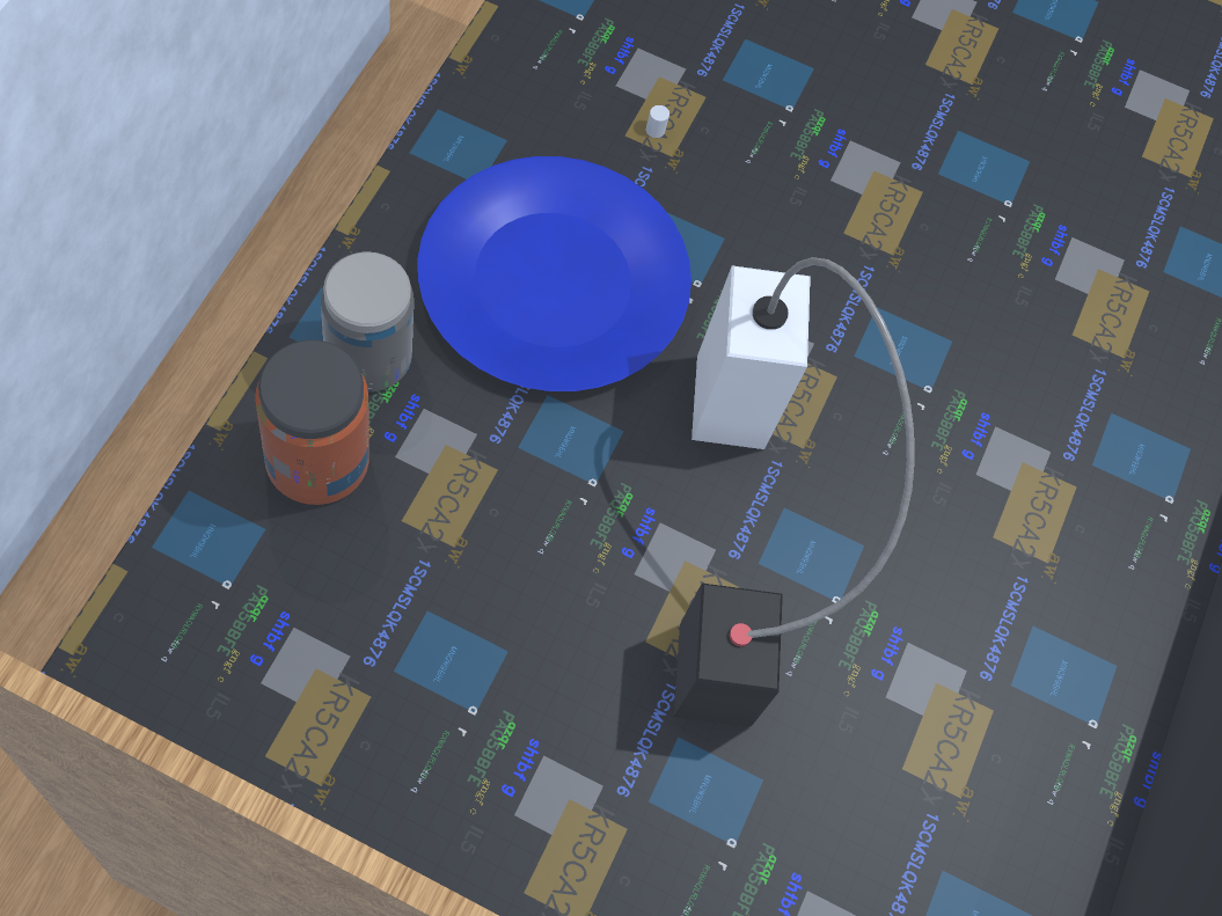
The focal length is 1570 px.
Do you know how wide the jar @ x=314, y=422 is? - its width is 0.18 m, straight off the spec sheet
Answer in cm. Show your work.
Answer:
Real size = 18.0 cm (from the question)
So the width is 18.0 cm.
